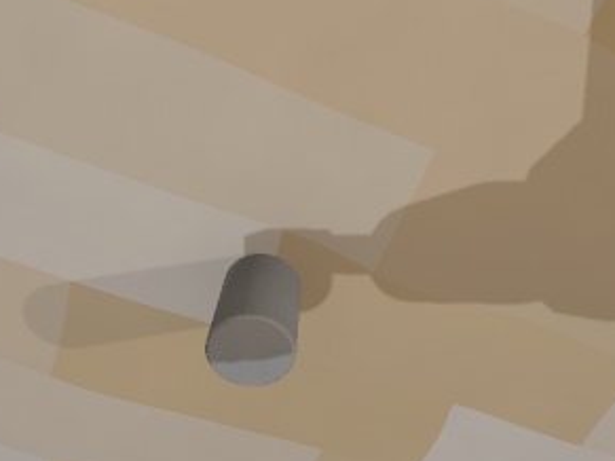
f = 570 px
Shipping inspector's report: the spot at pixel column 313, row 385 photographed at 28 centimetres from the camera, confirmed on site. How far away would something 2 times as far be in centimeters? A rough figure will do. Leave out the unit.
56

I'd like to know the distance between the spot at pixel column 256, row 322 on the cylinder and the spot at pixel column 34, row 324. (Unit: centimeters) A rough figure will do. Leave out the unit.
12

